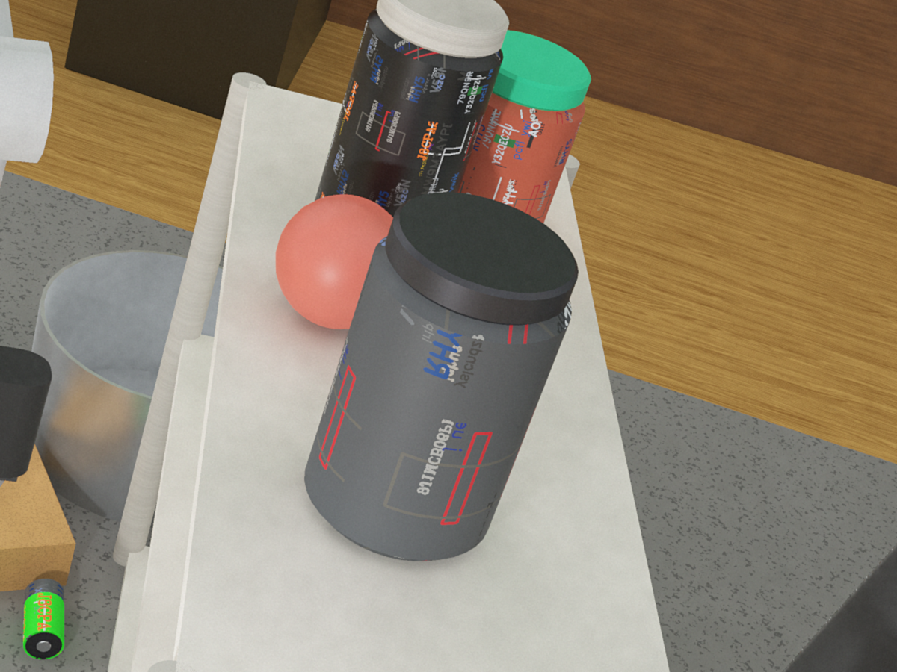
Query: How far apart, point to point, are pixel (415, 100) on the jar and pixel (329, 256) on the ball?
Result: The distance from pixel (415, 100) on the jar to pixel (329, 256) on the ball is 9.6 cm.
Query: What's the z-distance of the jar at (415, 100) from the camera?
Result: Measured from the camera, the jar at (415, 100) is 86.7 cm away.
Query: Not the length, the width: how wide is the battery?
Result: The width of the battery is 2.5 cm.
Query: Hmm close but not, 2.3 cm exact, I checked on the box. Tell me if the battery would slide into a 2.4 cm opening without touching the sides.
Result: Yes
